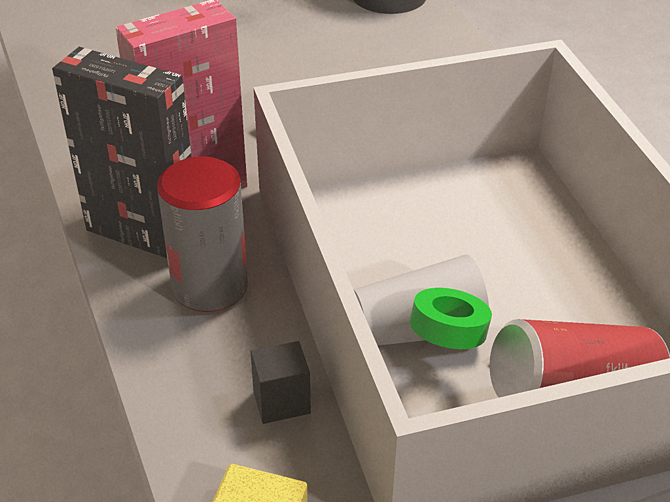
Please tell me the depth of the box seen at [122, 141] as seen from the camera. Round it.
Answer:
Roughly 85 cm
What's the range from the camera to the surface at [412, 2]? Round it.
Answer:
Roughly 124 cm
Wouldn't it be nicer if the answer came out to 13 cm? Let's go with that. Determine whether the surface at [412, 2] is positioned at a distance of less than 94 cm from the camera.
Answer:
No
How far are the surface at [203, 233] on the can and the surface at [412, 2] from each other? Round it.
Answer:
Roughly 55 cm
